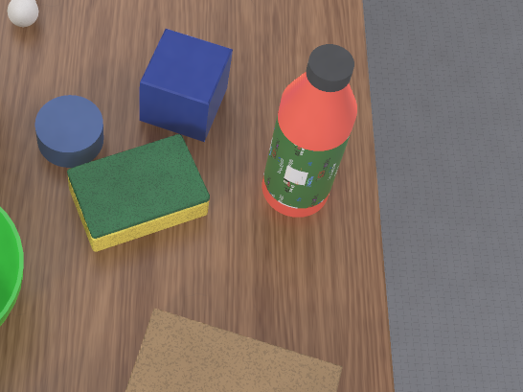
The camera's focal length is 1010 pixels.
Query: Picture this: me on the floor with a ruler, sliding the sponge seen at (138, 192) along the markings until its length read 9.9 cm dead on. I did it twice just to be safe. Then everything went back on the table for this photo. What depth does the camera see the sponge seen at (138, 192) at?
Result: 78.2 cm
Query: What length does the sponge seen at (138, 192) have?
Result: 9.9 cm
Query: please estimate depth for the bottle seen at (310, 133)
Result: 70.1 cm
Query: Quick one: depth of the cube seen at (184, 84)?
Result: 79.9 cm
